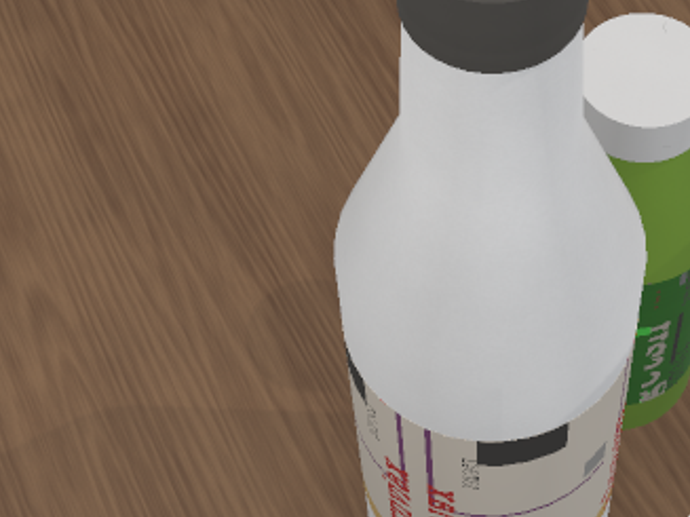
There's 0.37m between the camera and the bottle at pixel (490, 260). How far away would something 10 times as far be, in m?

3.7m

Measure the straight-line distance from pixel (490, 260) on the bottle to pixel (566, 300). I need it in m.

0.023m

